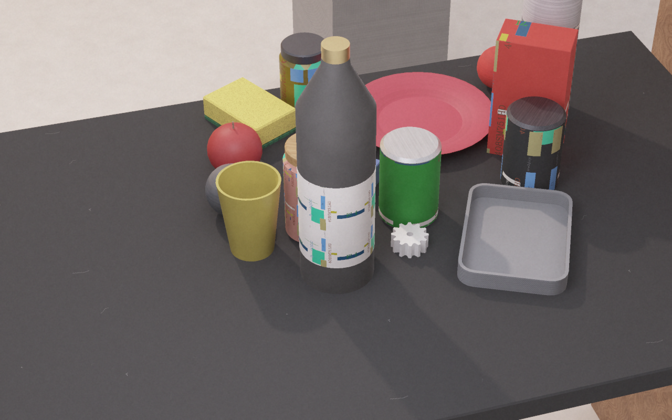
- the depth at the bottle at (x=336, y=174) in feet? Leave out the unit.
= 4.6
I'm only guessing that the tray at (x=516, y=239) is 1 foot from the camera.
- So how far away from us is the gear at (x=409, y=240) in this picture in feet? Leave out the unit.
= 5.1
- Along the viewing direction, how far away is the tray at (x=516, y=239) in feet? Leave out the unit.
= 5.1
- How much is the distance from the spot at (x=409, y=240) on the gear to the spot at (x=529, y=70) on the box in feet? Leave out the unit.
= 0.9
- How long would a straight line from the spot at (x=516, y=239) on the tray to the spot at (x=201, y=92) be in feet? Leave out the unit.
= 6.4
